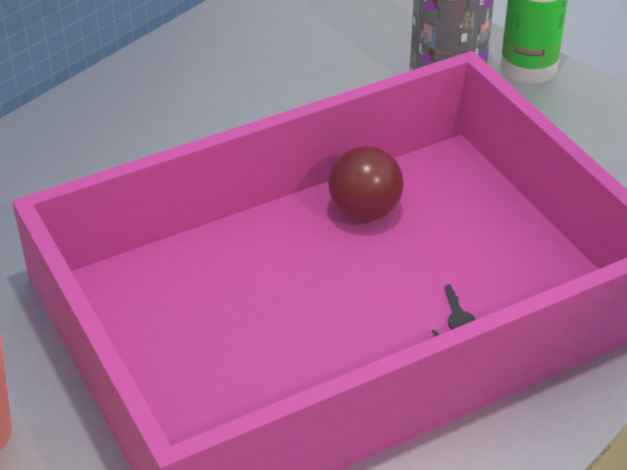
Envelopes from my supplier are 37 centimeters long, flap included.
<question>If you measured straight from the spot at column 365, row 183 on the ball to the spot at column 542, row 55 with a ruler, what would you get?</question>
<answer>About 25 centimeters.</answer>
